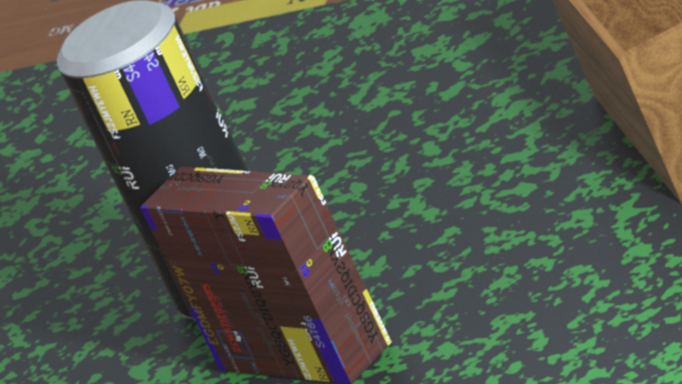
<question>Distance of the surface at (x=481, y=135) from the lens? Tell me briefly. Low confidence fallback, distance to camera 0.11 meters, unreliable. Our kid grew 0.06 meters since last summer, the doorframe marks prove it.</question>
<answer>About 2.48 meters.</answer>
